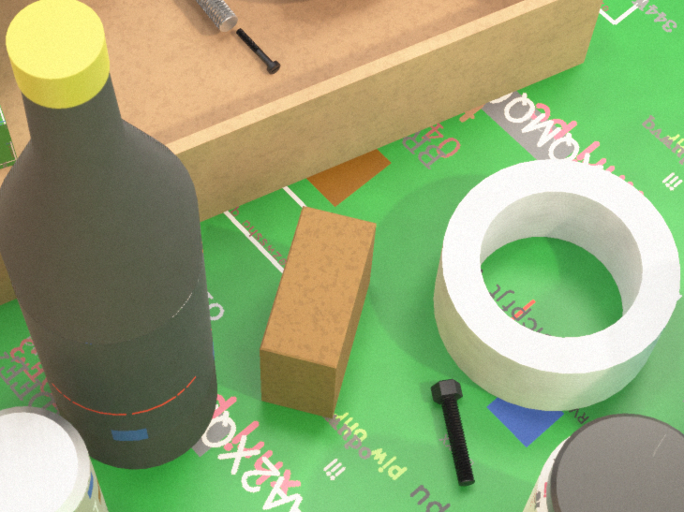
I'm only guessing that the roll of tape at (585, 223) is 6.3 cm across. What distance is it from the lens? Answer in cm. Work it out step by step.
Real size ≈ 10.9 cm
Edge pixels: (446, 231), (659, 337)
Apparent size = √((659 - 446)² + (337 - 231)²) = 238 px
Focal length ≈ 1550 px
Distance from the camera = focal length × real size / apparent size = 1550 × 10.9 / 238 = 71.0 cm
